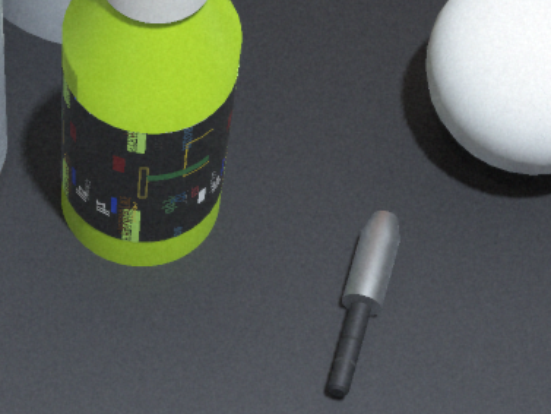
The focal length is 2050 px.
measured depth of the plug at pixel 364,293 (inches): 23.9
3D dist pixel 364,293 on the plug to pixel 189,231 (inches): 2.2
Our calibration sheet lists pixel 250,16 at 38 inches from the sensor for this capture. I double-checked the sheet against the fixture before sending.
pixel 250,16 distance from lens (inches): 38
